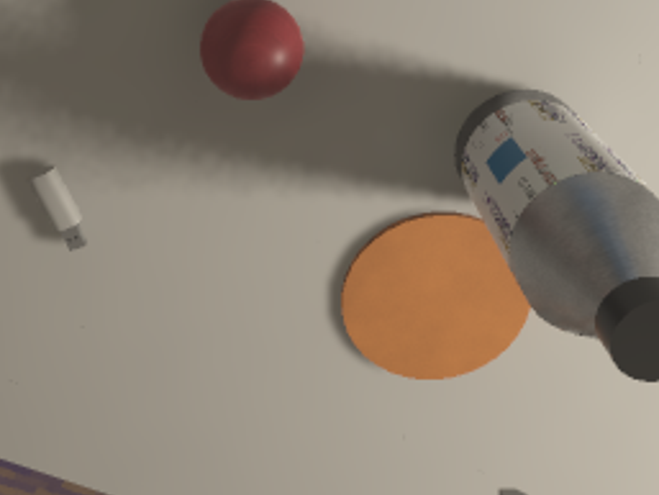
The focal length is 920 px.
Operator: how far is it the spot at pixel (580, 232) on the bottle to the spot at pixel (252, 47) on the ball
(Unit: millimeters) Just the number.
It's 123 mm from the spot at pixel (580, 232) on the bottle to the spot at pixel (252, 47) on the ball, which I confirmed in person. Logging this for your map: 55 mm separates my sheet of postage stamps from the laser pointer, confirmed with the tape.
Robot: 123
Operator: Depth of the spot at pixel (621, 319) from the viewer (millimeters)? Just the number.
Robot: 262
